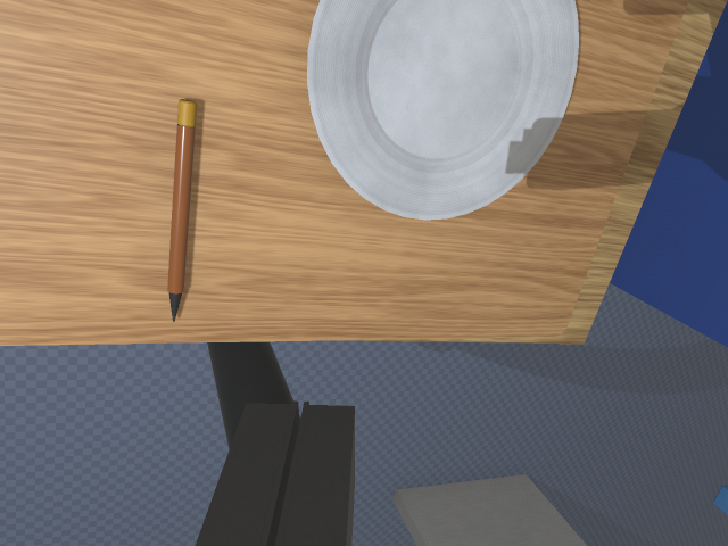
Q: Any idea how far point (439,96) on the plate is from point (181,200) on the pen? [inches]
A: 7.4 inches
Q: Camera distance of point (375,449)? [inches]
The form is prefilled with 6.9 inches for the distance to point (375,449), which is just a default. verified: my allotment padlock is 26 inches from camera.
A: 68.5 inches
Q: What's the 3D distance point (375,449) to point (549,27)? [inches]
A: 62 inches
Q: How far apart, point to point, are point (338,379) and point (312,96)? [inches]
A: 51.8 inches
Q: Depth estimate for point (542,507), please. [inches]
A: 76.2 inches
